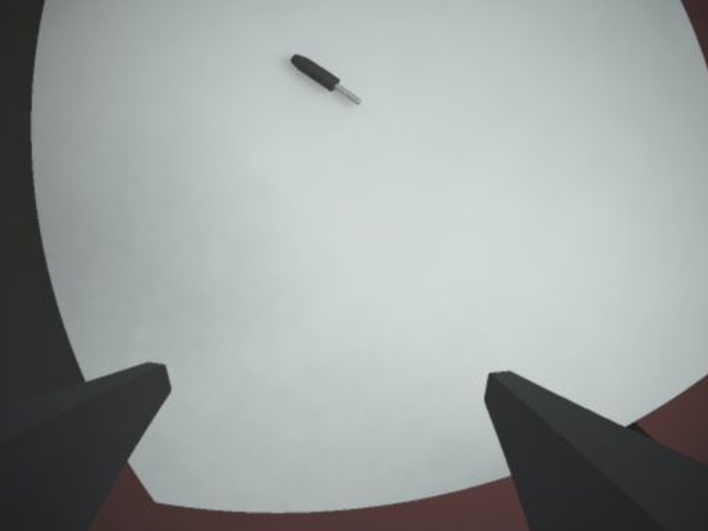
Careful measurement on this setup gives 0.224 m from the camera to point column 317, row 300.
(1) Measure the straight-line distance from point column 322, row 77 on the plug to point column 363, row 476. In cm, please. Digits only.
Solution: 31.6
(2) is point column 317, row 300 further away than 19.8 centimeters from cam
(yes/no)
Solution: yes
